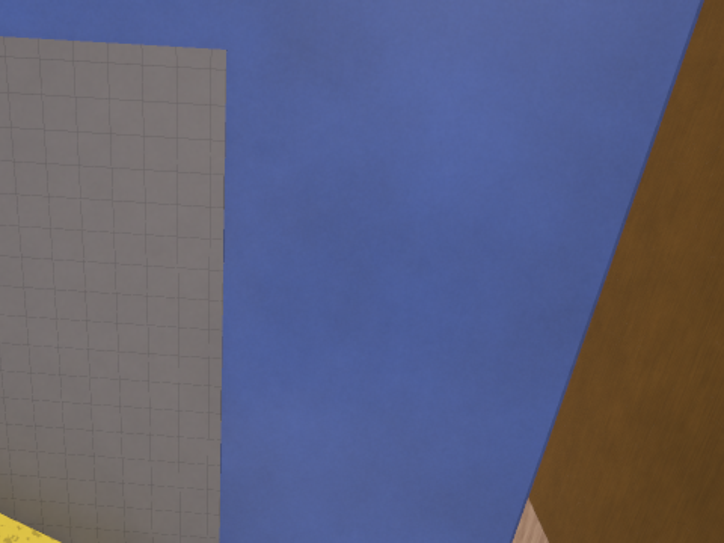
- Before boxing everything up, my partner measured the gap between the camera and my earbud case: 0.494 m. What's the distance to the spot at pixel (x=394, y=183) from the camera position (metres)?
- approximately 0.176 m
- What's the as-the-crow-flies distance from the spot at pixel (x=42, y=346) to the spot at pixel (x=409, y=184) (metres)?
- approximately 0.128 m
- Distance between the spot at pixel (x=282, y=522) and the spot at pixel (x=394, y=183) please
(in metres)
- approximately 0.124 m
